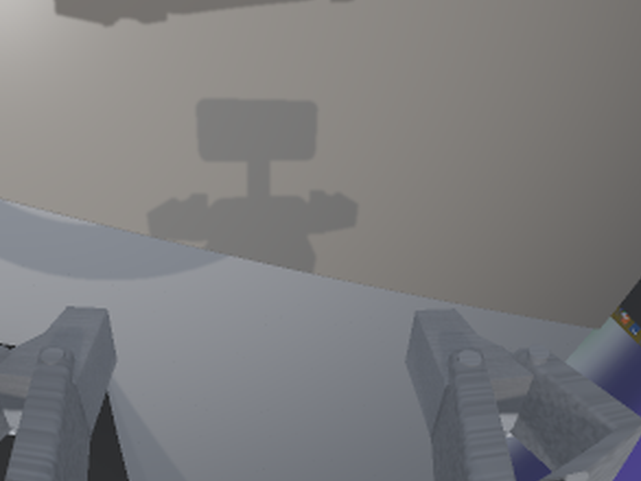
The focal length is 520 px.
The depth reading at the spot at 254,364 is 2070 mm.
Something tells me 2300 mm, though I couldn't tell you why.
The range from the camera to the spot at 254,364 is 2070 mm.
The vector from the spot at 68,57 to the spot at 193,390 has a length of 1918 mm.
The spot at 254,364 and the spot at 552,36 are 1841 mm apart.
